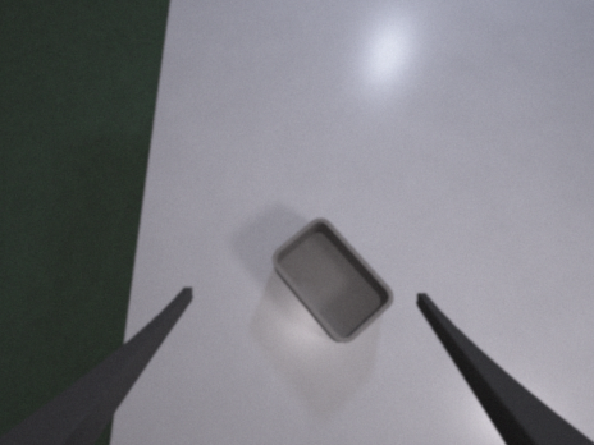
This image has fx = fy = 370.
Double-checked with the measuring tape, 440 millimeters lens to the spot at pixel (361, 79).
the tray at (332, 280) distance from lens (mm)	364
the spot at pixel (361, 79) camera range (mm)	440
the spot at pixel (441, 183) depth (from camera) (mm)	398
